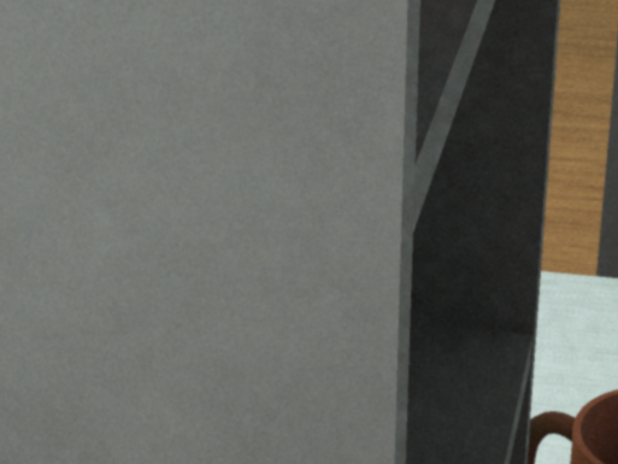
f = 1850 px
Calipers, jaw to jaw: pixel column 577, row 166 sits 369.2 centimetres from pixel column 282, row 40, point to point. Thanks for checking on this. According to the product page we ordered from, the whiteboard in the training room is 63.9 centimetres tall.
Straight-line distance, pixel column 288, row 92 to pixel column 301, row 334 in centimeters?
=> Approximately 5.1 centimetres
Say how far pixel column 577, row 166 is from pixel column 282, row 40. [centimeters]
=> 369.2 centimetres
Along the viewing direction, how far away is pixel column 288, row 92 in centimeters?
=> Approximately 33.3 centimetres
